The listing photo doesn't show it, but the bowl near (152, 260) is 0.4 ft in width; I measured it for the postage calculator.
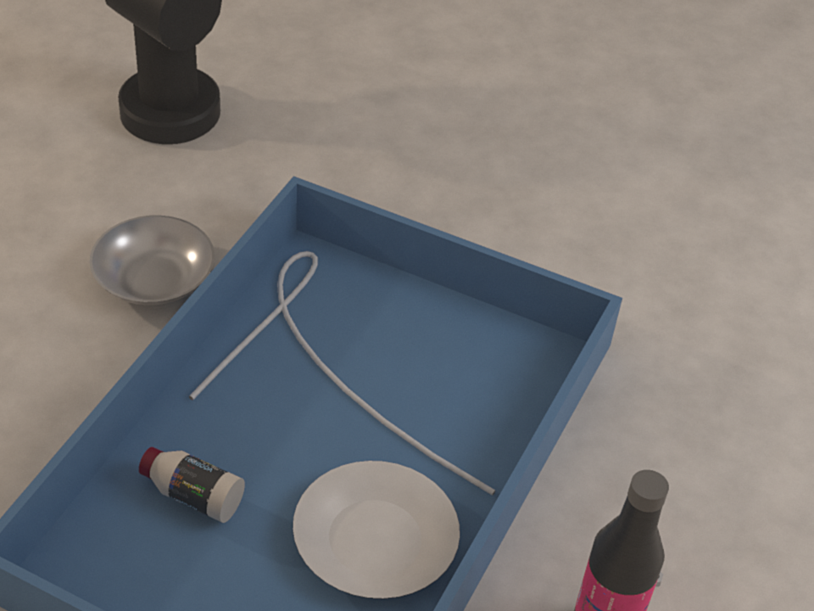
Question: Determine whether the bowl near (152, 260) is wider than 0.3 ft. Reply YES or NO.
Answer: YES

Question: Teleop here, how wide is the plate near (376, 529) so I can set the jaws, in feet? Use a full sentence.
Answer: The plate near (376, 529) measures 0.5 ft across.

